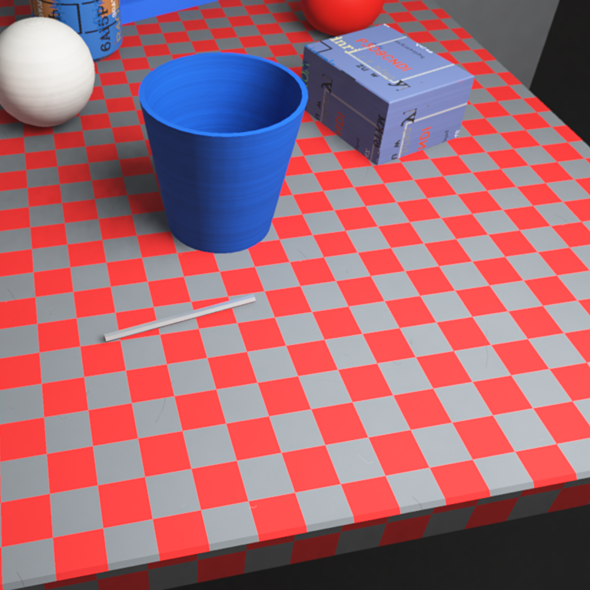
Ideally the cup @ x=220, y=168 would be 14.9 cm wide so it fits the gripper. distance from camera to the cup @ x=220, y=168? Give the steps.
Physical size ~ 7.7 cm
Endpoints: (146, 129), (286, 170)
Apparent size = sqrt((286 - 146)**2 + (170 - 129)**2) = 146 px
Focal length ~ 740 px
Distance from the camera = focal length * physical size / apparent size = 740 * 7.7 / 146 = 39.0 cm
